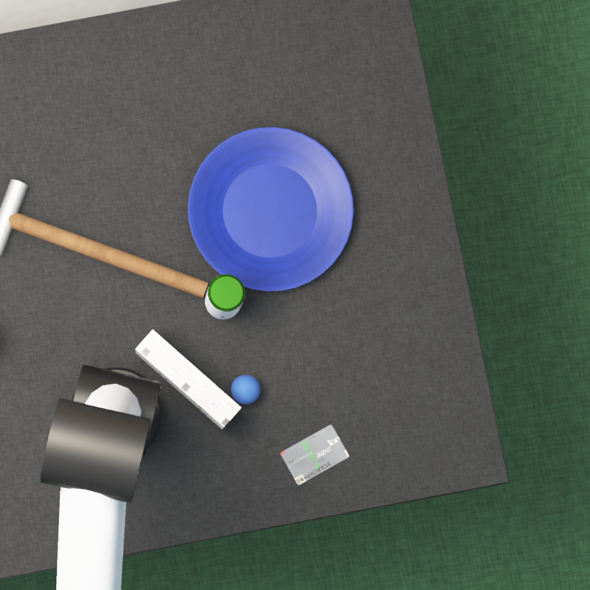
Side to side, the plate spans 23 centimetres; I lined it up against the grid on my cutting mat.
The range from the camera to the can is 273 centimetres.
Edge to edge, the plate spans 23 centimetres.
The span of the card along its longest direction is 8 centimetres.
